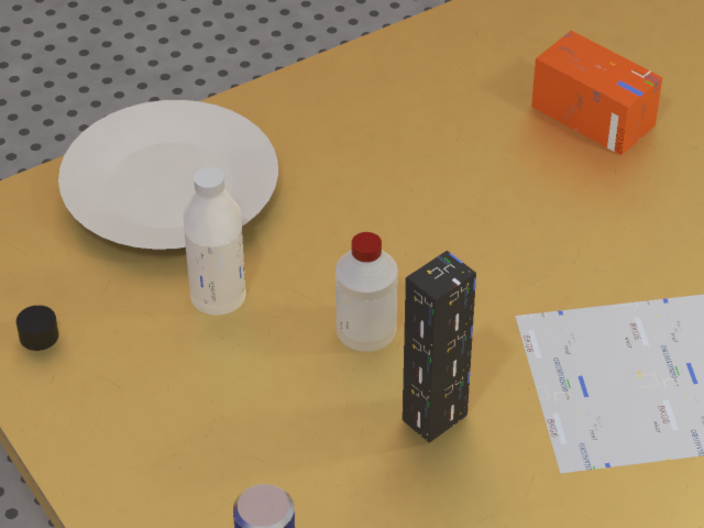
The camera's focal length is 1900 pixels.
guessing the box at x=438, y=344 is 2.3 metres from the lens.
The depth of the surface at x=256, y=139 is 2.14 metres.
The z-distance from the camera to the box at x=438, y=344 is 1.76 metres.
